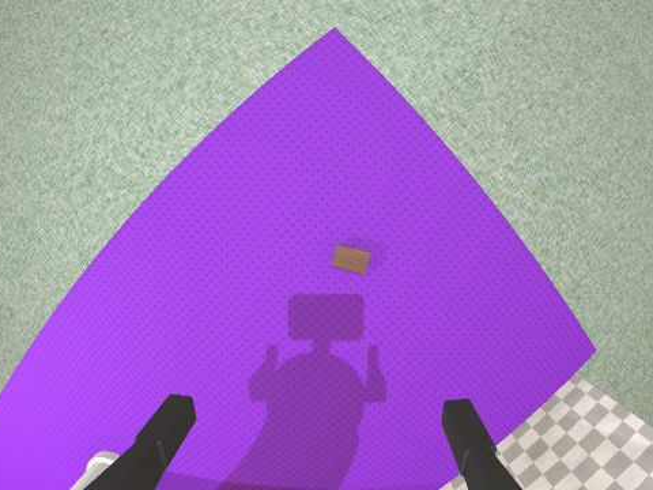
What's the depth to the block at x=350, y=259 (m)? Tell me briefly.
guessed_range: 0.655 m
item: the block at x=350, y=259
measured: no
0.395 m from the camera.
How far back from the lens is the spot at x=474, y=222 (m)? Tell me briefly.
I'd say 0.404 m.
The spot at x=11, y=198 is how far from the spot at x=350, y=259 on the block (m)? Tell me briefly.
I'd say 1.47 m.
